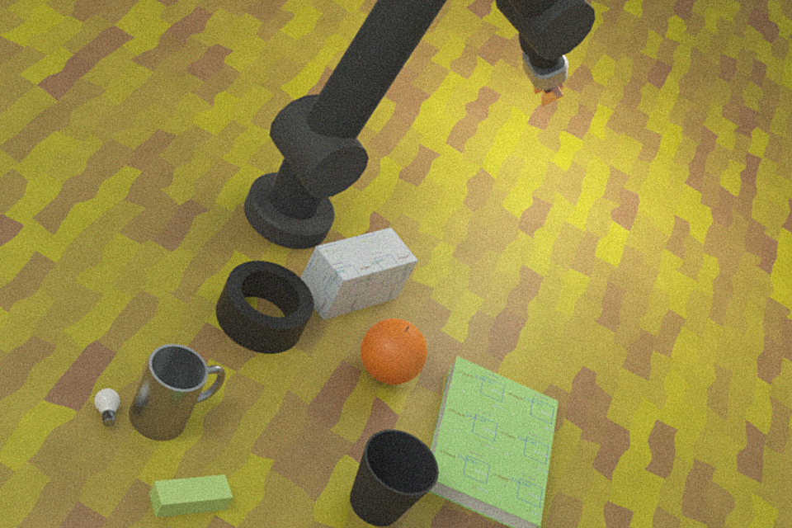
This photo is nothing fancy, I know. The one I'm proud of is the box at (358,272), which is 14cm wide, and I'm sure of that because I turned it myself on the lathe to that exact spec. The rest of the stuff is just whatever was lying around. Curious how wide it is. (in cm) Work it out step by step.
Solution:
True size ≈ 14.0 cm, as given
There's nothing to calculate: the width is 14.0 cm.
